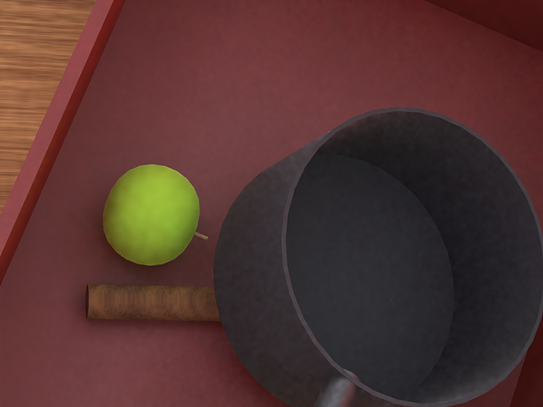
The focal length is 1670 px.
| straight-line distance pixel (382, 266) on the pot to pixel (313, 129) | 0.13 metres |
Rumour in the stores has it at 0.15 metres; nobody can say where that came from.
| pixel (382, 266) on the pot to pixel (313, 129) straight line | 0.13 metres |
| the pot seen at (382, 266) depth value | 1.2 metres |
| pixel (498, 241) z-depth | 1.17 metres |
